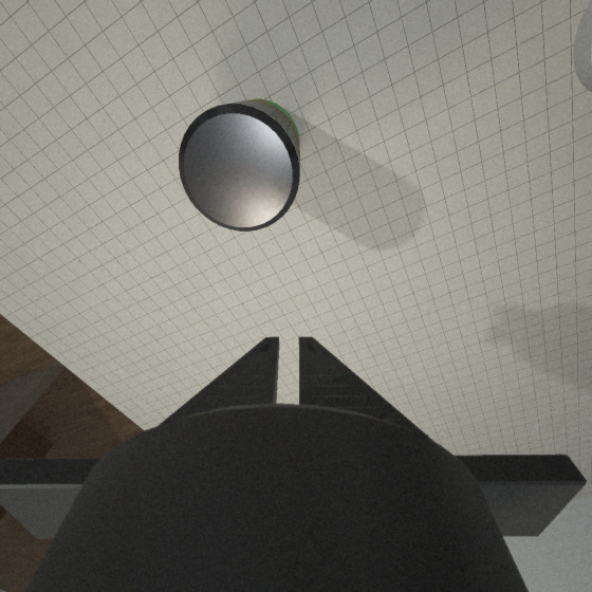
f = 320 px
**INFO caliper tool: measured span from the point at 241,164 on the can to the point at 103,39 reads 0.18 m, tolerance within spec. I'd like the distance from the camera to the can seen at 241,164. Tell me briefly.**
The can seen at 241,164 sits 0.166 m from the camera.

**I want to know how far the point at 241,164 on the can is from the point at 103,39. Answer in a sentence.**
In the real scene, the point at 241,164 on the can and the point at 103,39 are separated by 0.18 m, point to point.

